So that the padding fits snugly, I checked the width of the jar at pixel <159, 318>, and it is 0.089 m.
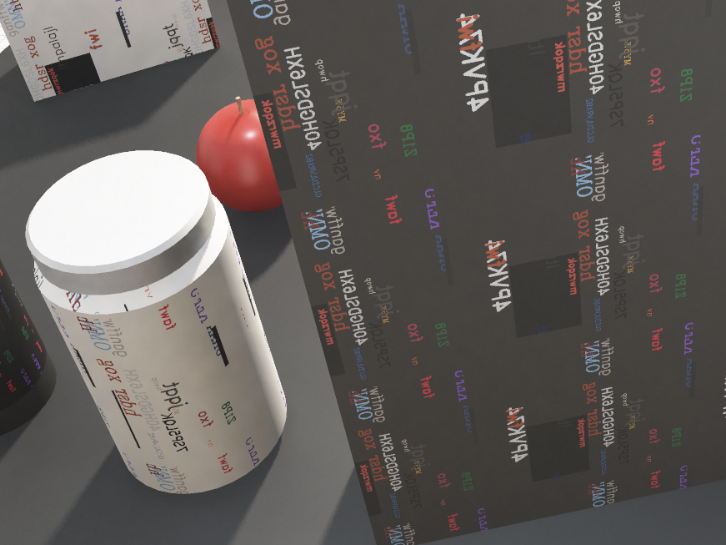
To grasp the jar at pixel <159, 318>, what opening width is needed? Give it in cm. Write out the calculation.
Physical span ~ 8.9 cm, as given
No estimate is needed, so the answer is 8.9 cm.
